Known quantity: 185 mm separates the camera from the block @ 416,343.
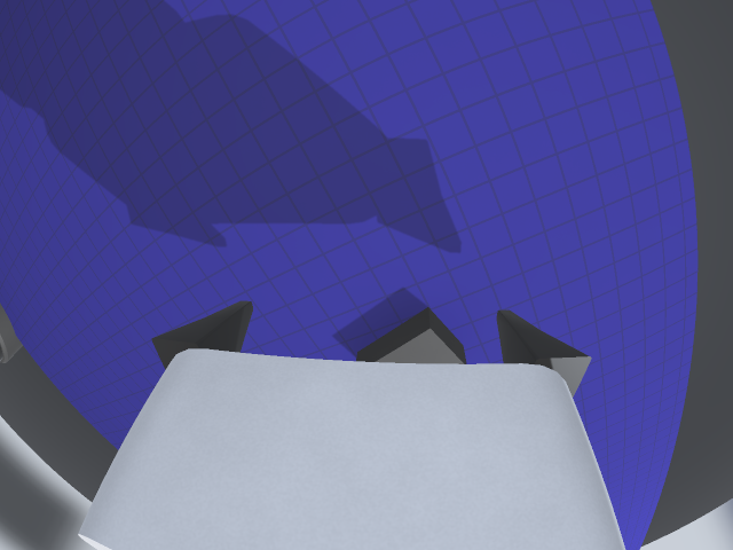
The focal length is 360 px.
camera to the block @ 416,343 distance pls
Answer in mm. 185 mm.
